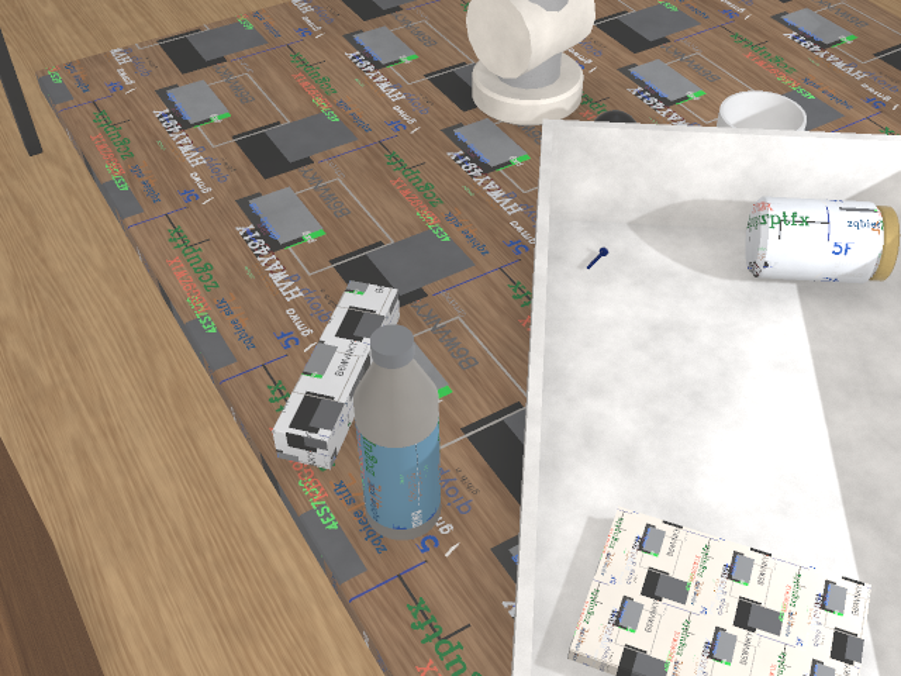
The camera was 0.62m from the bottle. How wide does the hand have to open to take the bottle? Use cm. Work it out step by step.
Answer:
Depth = 62.0 cm (as stated)
Edge pixels: (357, 433), (439, 431)
Apparent span = sqrt((439 - 357)^2 + (433 - 431)^2) = 82 px
Focal length: about 1030 px
Physical span = depth * apparent span / focal length = 62.0 * 82 / 1030 = 4.9 cm
